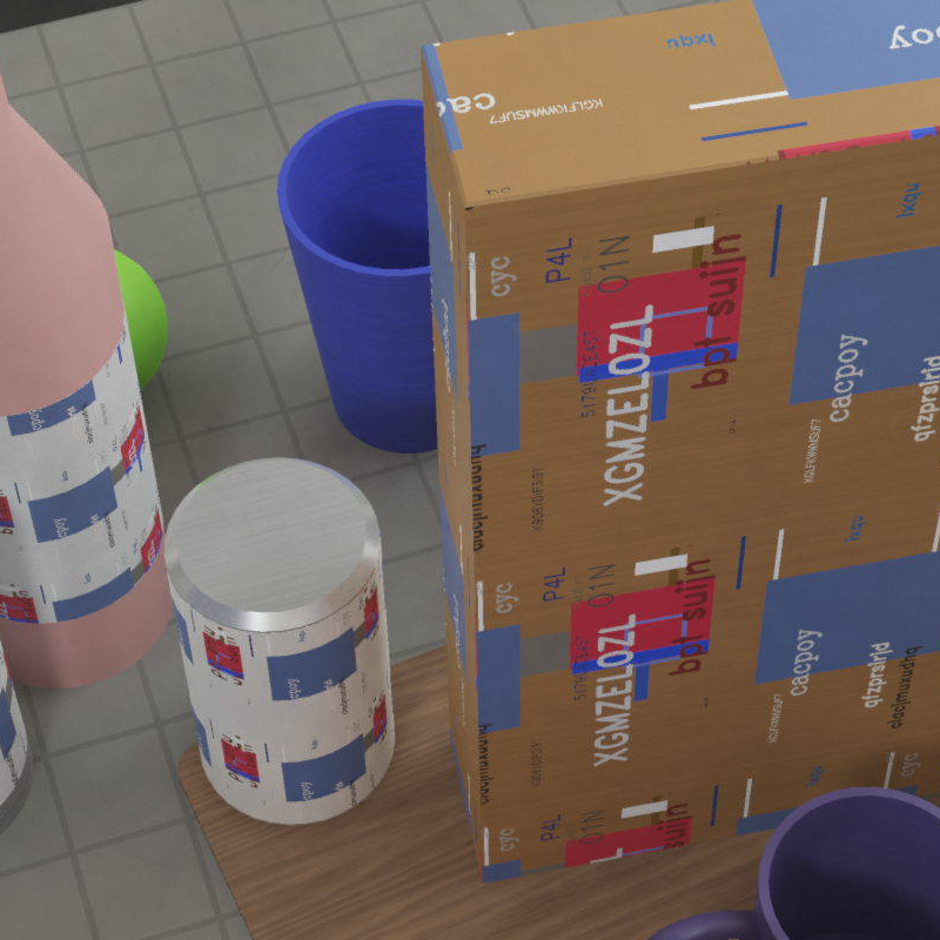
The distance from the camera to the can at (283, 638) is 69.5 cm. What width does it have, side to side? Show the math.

Distance from the camera ≈ 69.5 cm, as given
Edge pixels: (180, 649), (387, 634)
Size in pixels = √((387 - 180)² + (649 - 634)²) = 208 px
Focal length ≈ 2650 px
Actual size = distance from the camera × size in pixels / focal length = 69.5 × 208 / 2650 = 5.5 cm
